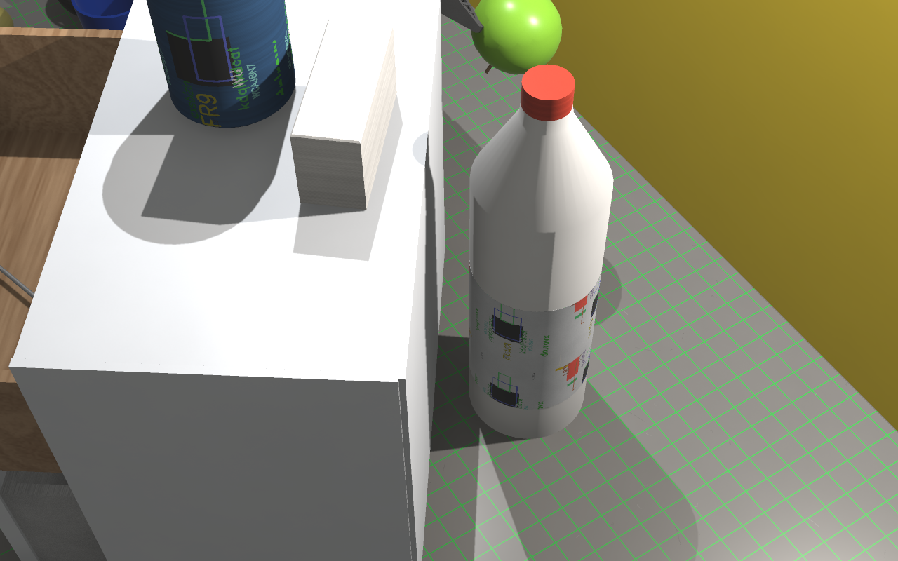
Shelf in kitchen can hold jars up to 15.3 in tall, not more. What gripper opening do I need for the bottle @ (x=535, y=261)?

3.3 in

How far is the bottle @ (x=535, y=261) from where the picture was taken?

29.3 in

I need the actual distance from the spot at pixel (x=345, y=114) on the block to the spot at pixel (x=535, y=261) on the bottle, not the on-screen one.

6.1 in

